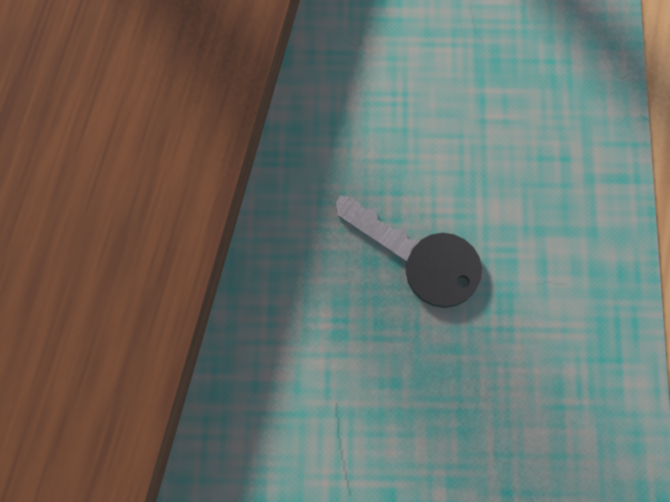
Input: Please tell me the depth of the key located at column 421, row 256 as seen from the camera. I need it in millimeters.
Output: 309 millimetres
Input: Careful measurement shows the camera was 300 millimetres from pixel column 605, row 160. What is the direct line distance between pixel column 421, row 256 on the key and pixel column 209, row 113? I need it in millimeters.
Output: 73 millimetres
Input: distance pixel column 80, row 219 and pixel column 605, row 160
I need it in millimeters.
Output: 154 millimetres
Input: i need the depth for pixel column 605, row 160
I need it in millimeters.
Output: 300 millimetres
